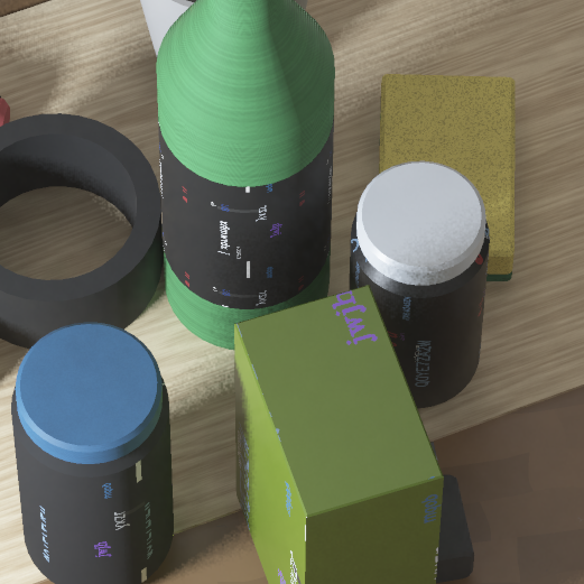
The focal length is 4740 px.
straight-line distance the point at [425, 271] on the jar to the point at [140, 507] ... 16 centimetres.
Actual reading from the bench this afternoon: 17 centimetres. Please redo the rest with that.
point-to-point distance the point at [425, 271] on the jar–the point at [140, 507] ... 17 centimetres.
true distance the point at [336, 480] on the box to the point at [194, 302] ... 23 centimetres.
